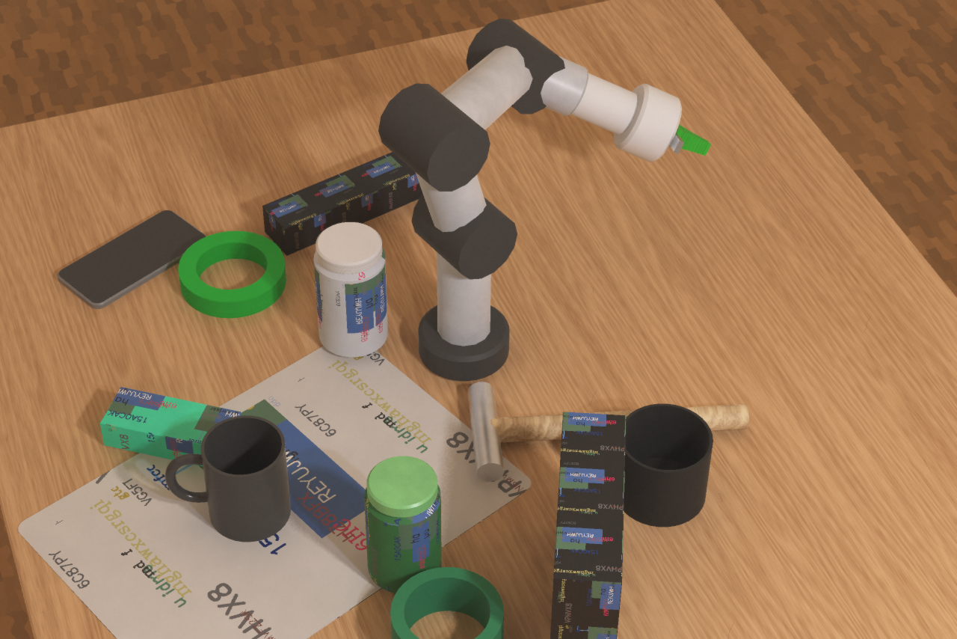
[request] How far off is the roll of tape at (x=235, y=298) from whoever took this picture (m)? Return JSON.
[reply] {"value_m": 2.01}
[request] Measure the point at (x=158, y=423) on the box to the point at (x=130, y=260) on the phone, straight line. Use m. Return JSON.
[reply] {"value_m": 0.28}
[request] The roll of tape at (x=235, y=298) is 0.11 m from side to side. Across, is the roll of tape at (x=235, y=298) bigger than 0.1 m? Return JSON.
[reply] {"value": true}
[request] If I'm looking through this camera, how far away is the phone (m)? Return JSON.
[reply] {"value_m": 2.05}
